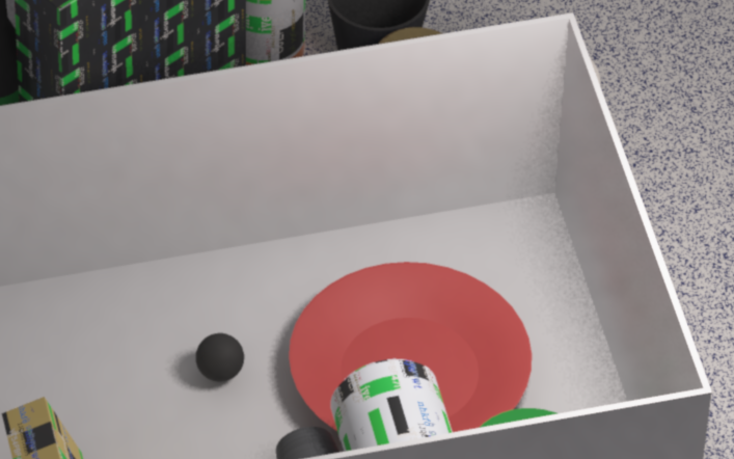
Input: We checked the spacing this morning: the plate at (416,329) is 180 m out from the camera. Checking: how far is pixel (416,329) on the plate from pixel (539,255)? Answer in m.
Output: around 0.13 m
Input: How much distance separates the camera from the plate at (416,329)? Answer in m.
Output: 180 m can't be right. It looks like about 3.93 m.
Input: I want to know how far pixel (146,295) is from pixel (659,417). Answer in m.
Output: around 0.52 m
